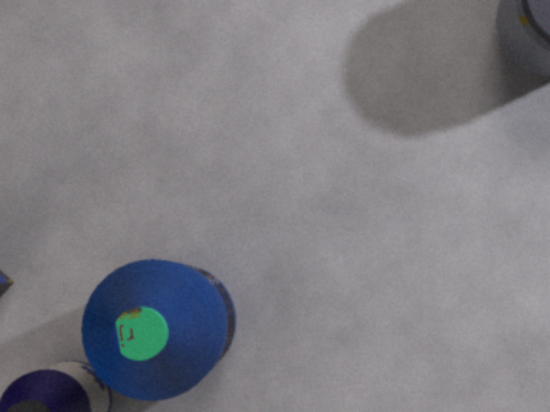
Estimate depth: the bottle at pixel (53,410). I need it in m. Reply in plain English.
Looks like 0.972 metres.
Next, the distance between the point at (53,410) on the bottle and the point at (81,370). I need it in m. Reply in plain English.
Around 0.116 metres.
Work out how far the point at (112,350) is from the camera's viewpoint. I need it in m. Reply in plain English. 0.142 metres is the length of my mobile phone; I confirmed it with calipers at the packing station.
The point at (112,350) sits about 0.874 metres away.
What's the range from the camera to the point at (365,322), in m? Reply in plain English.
The camera is 1.145 metres from the point at (365,322).
